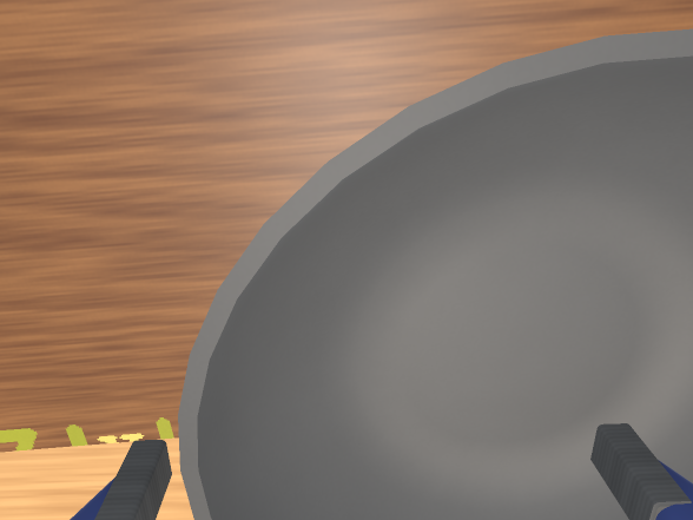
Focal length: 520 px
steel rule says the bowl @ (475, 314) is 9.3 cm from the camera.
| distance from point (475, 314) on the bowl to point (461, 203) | 2.2 cm. |
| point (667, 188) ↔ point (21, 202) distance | 10.2 cm. |
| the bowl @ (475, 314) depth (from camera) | 9.3 cm. |
